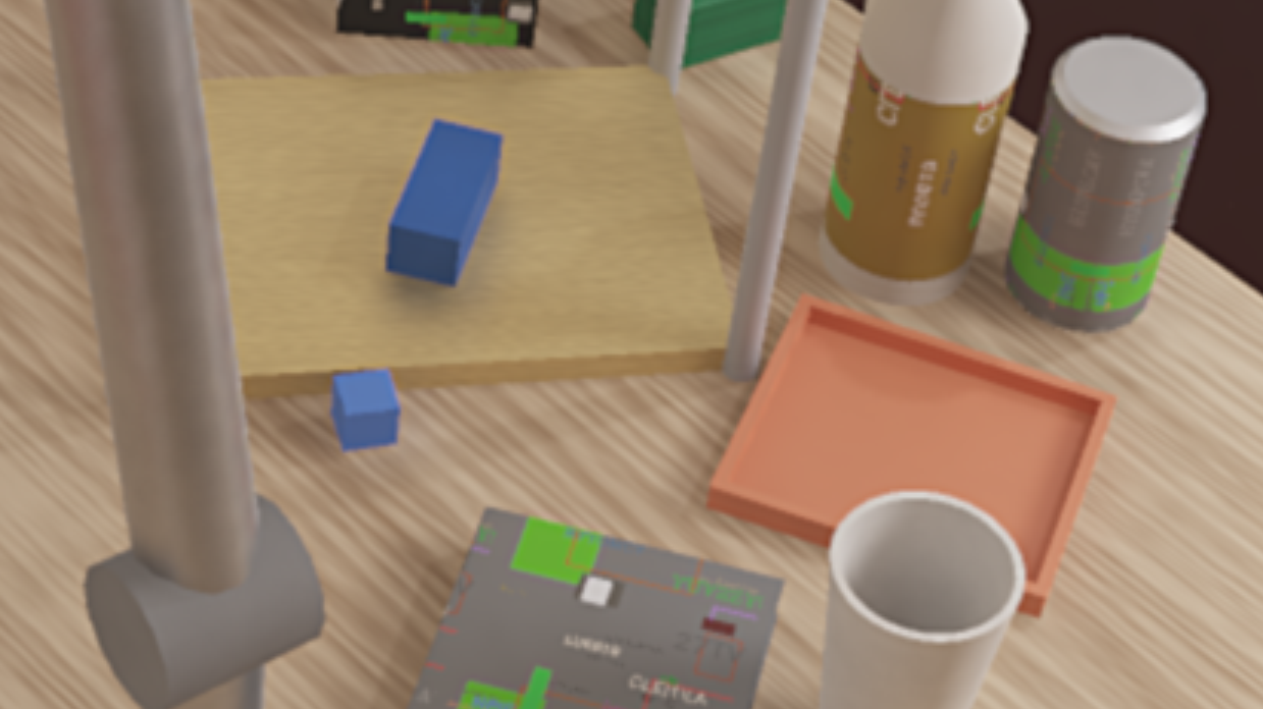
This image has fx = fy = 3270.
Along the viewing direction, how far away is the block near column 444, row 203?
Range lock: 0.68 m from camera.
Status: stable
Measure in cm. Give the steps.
Distance = 68.0 cm (as stated)
No estimate is needed, so the answer is 68.0 cm.
